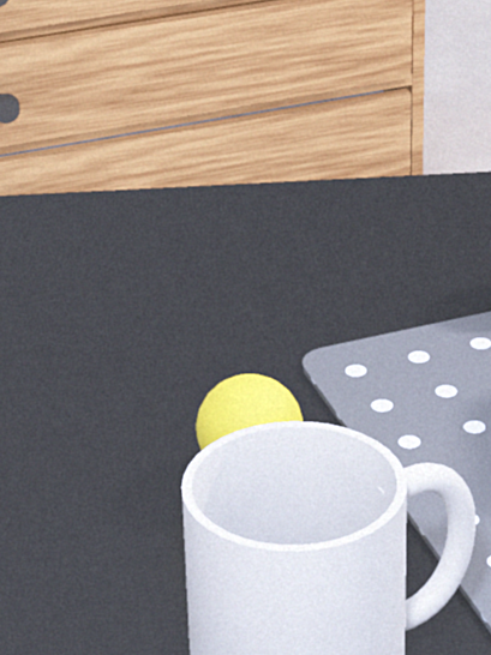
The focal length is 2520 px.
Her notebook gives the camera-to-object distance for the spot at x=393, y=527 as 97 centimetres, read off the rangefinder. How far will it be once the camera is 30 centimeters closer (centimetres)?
67 centimeters
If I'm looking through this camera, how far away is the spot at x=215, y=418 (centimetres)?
around 116.5 centimeters
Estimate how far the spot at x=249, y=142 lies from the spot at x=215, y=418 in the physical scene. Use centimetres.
around 168 centimeters
